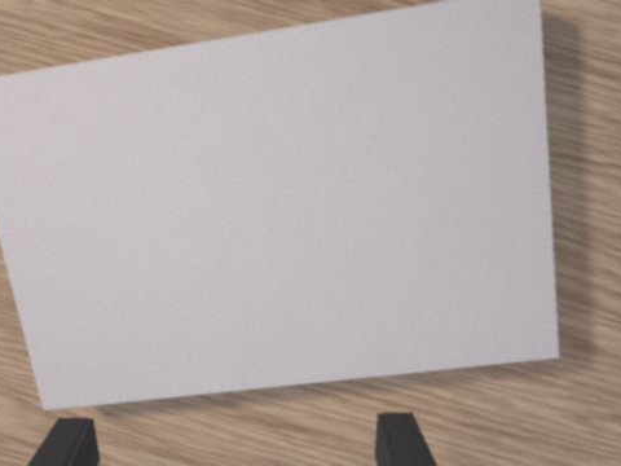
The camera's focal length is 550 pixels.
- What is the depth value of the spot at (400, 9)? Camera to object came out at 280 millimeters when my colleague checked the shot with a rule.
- 280 millimeters.
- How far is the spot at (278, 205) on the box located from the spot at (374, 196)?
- Approx. 52 millimeters.
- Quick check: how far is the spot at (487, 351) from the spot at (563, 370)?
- Approx. 80 millimeters.
